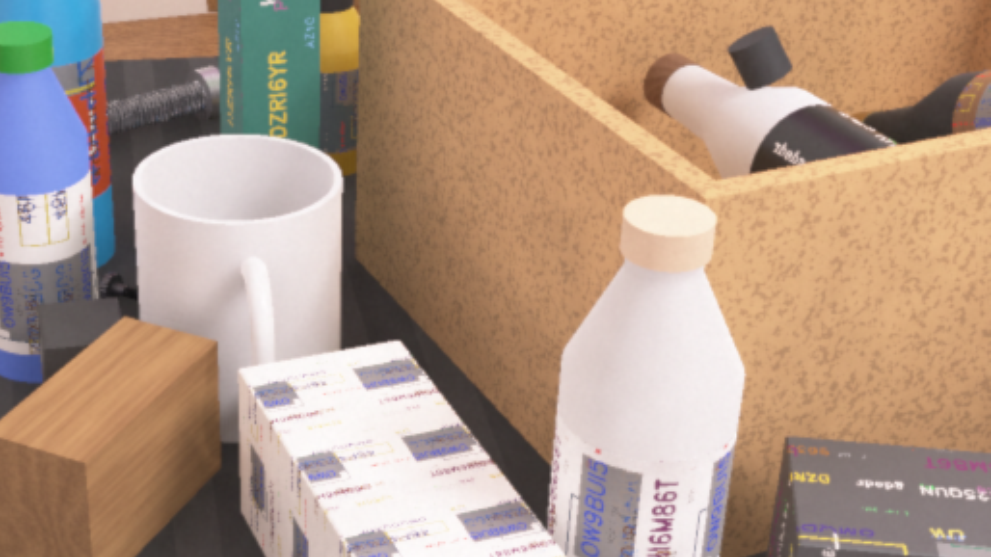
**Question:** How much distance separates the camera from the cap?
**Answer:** 86.4 cm

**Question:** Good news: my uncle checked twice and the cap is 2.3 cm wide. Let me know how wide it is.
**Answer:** 2.3 cm

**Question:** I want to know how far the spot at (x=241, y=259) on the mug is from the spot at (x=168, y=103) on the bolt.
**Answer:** 34.8 cm

